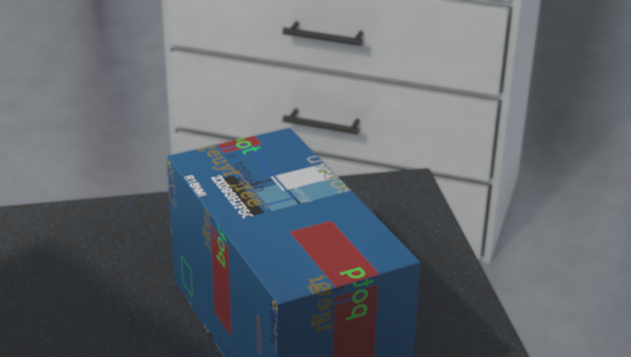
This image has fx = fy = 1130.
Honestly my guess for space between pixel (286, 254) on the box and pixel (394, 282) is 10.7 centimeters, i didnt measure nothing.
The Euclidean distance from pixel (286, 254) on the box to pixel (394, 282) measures 4.8 centimeters.
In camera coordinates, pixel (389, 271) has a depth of 47.6 centimeters.
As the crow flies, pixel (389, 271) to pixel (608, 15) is 220.7 centimeters.
